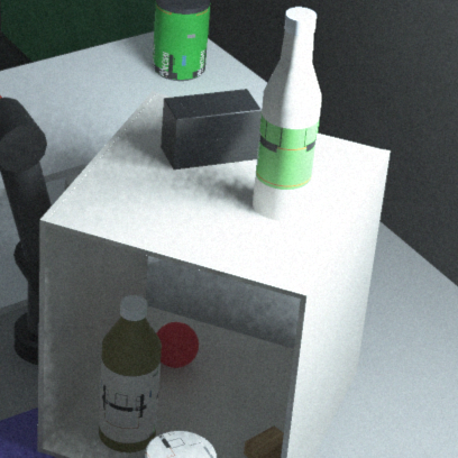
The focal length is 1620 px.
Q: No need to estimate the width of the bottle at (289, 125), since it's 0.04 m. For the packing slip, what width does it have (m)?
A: 0.04
